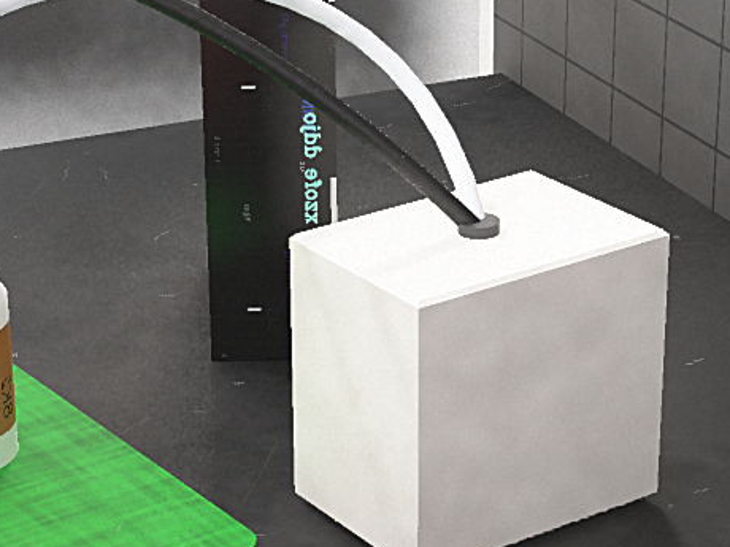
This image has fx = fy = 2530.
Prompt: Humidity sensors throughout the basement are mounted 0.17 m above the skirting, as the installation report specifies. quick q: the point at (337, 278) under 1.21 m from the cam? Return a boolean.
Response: True

